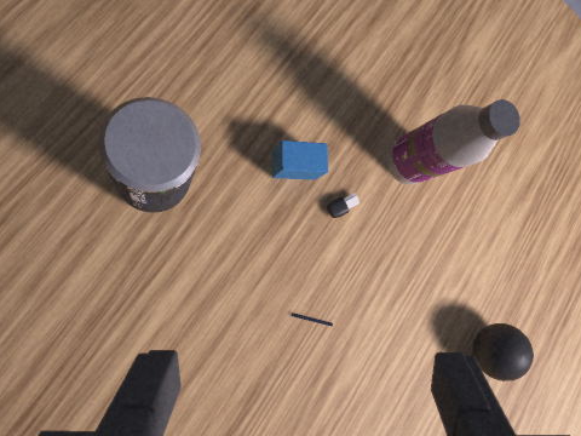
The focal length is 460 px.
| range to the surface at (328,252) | 0.468 meters |
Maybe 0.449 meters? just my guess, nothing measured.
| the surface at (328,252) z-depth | 0.468 meters |
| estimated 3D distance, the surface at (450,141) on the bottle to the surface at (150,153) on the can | 0.248 meters |
